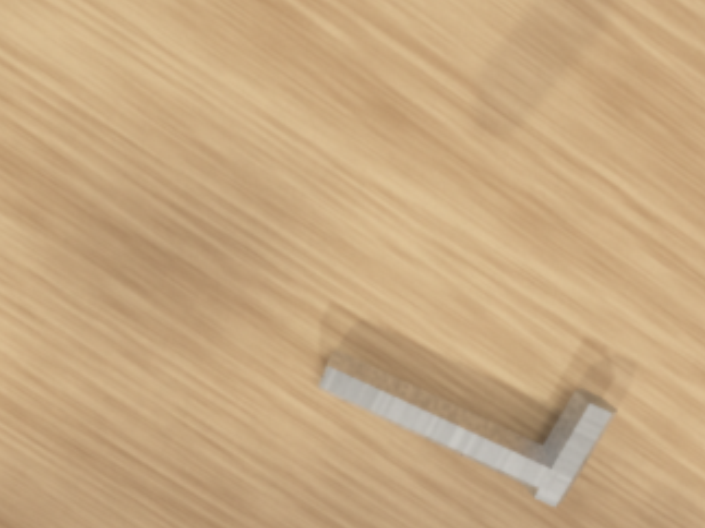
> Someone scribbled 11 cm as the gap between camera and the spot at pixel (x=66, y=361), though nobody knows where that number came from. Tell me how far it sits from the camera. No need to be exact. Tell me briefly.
The depth is 15 cm.
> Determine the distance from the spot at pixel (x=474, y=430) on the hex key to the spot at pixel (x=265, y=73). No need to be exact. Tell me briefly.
My estimate is 7 cm.
